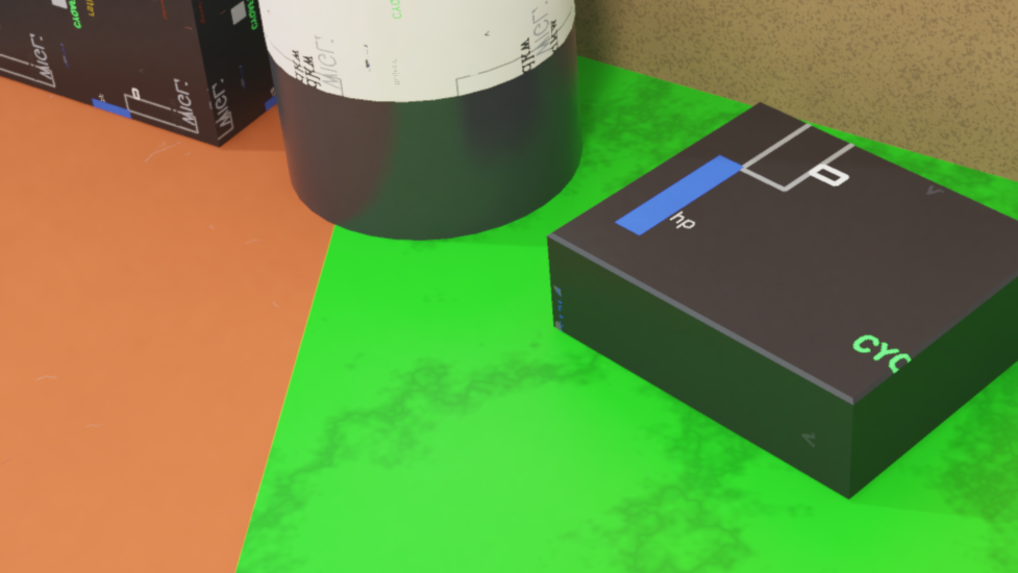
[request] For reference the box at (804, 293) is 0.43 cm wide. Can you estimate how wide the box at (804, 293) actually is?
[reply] Roughly 9.2 cm. The 0.43 cm figure must have the wrong number or unit.
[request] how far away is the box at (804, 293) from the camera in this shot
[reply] ~42.2 cm
